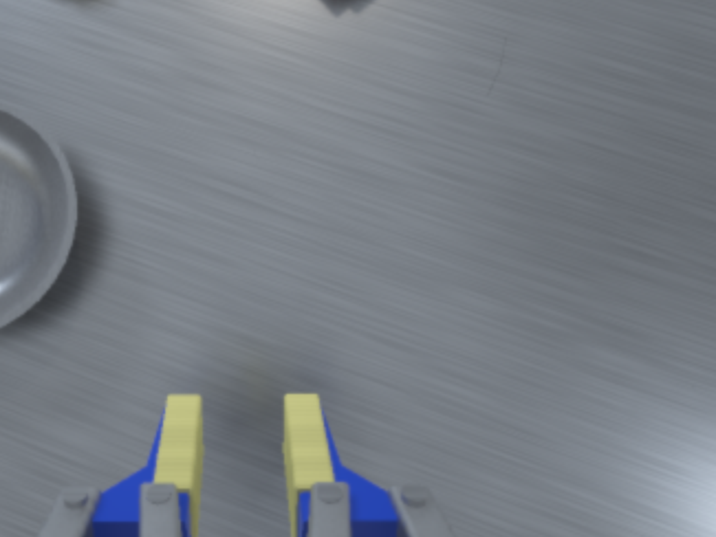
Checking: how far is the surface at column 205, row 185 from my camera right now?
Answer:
25cm.
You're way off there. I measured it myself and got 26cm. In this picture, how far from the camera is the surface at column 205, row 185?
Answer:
26cm.
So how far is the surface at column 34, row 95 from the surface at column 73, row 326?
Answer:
10.1cm.
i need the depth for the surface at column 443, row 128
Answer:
27.6cm.
